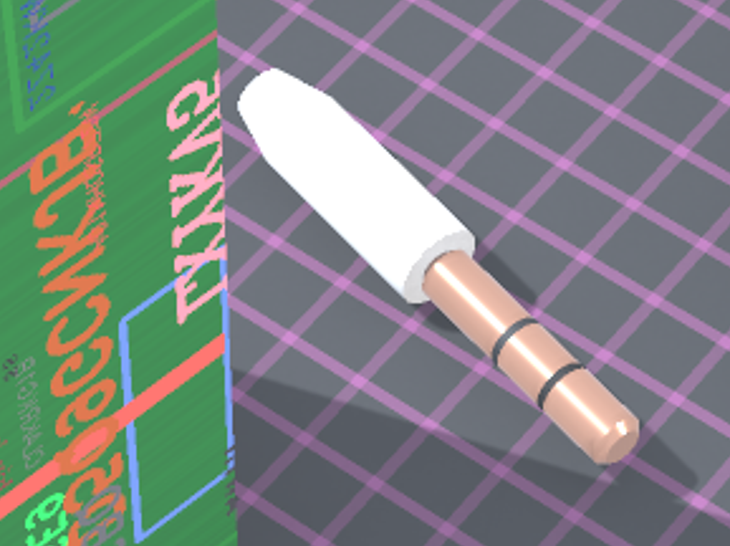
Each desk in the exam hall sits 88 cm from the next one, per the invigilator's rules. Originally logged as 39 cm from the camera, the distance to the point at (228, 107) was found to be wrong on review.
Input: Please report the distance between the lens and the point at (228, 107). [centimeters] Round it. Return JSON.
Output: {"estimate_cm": 45}
